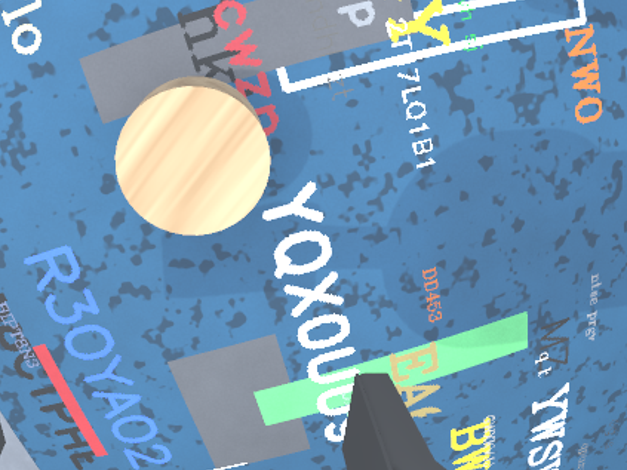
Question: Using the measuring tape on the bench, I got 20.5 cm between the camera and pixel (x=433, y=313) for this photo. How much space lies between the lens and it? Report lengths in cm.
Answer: 20.5 cm.

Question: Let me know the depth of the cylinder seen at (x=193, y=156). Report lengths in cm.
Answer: Approx. 14.5 cm.

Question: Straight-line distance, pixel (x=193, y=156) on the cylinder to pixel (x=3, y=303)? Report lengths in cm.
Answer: Approx. 9.5 cm.

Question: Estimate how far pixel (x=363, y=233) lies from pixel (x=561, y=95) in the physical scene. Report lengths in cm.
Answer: Approx. 8.5 cm.

